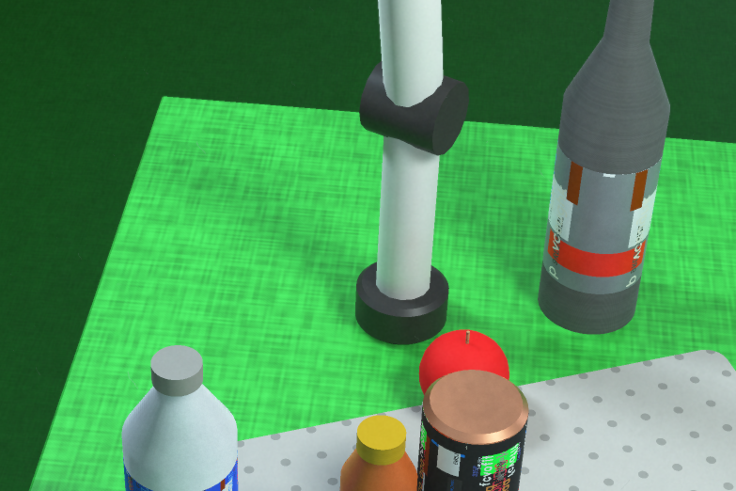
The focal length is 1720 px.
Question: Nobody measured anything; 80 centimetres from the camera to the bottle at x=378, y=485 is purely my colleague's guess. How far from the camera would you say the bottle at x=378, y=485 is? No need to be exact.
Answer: The depth is 105 centimetres.

